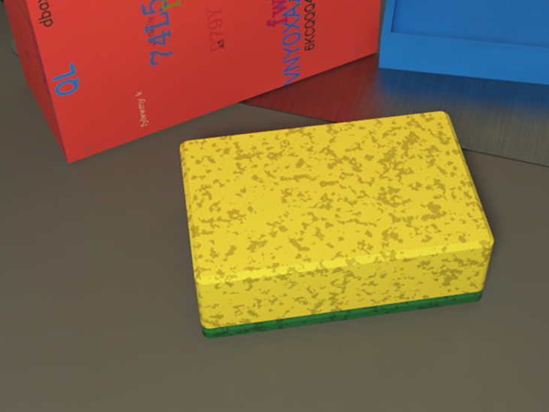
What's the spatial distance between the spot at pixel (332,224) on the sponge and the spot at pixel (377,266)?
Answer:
0.023 m or so.
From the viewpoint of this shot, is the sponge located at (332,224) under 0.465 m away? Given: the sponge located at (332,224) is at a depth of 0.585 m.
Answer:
Nope
